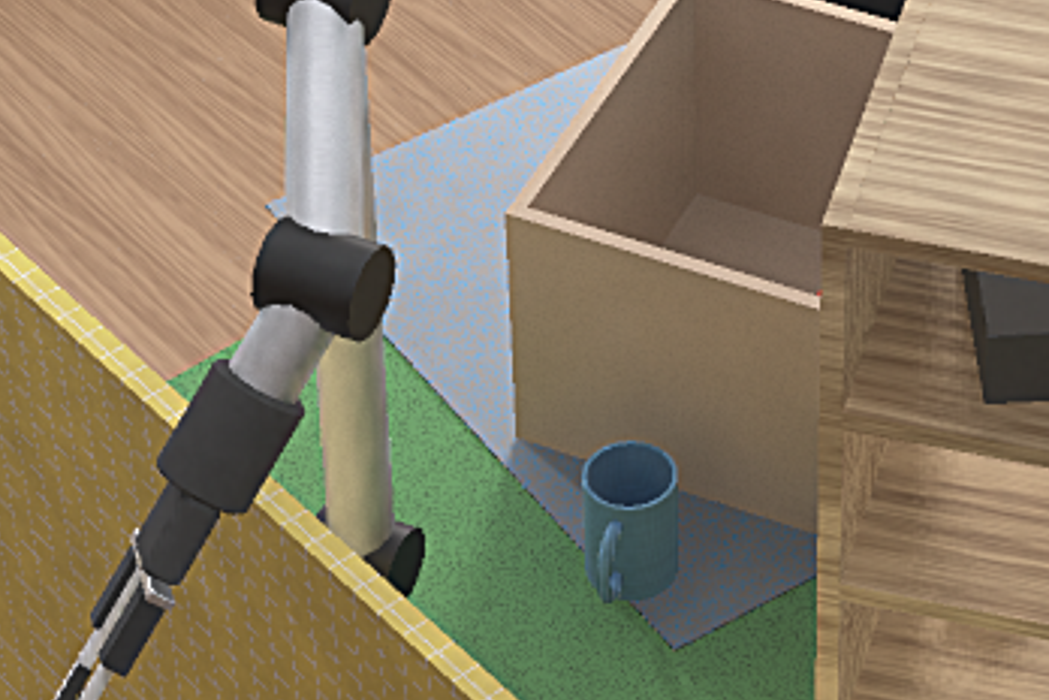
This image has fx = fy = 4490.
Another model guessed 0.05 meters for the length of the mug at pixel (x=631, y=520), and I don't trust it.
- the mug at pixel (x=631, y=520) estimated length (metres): 0.11
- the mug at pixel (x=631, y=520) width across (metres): 0.06
